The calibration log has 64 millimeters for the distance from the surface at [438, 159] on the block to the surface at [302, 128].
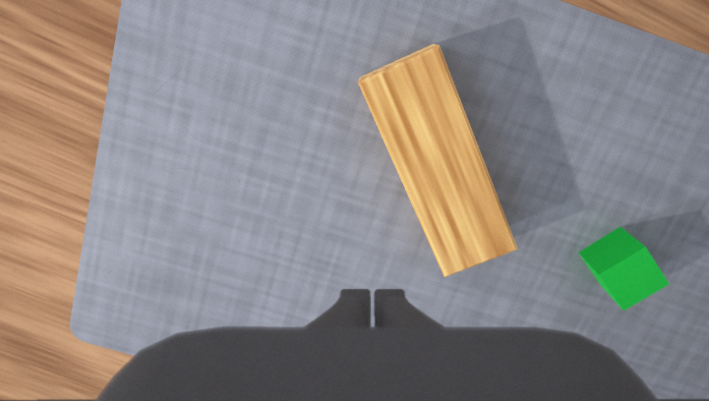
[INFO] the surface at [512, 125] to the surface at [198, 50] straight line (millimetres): 141
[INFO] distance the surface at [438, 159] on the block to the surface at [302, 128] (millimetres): 64
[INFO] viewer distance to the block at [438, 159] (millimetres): 193
